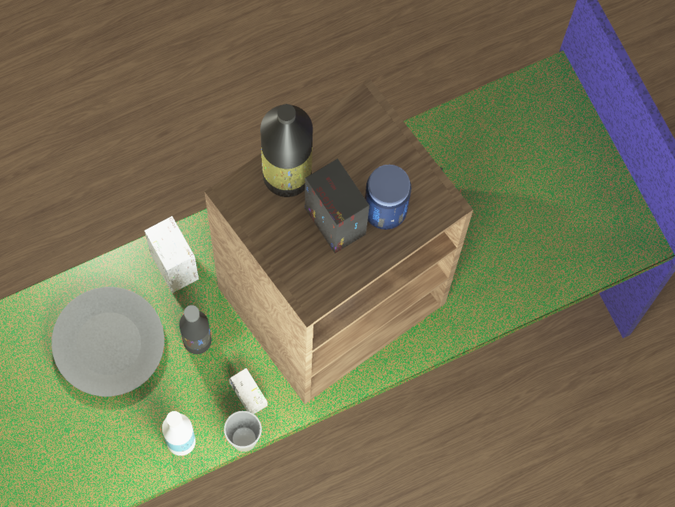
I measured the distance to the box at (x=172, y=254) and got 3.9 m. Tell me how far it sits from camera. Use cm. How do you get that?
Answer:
Depth = 390.0 cm (given)
Answer: 390.0 cm
